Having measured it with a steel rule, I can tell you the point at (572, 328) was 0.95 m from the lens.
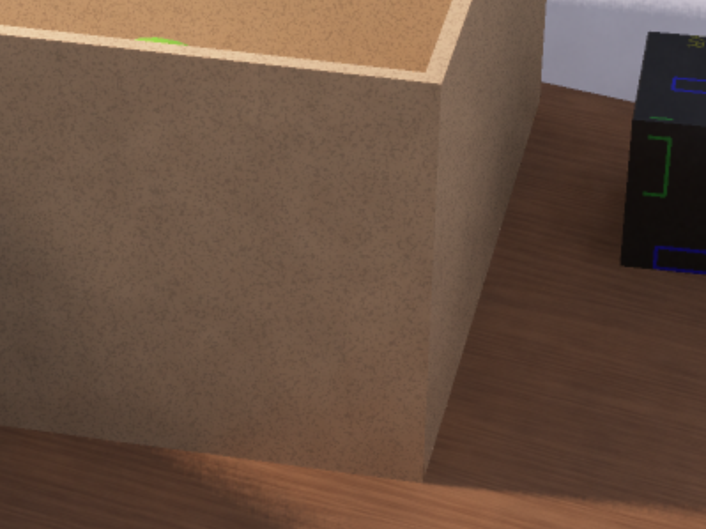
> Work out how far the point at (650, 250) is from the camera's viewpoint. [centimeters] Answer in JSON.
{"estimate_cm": 97.4}
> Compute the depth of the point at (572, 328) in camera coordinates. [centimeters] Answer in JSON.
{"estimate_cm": 95}
